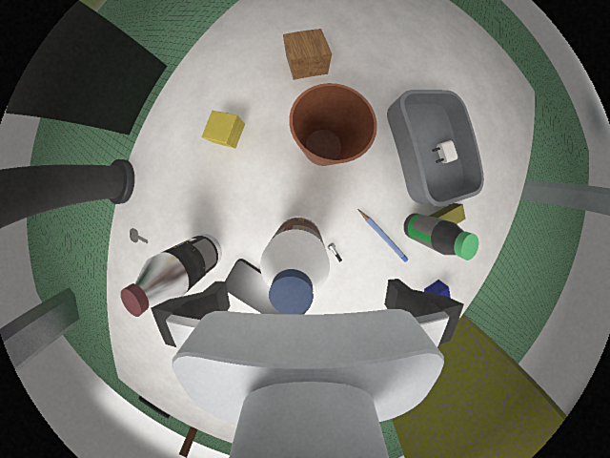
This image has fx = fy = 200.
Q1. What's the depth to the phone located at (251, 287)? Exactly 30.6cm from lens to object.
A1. 30.6cm.

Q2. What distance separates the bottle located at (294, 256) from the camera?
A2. About 15.3cm.

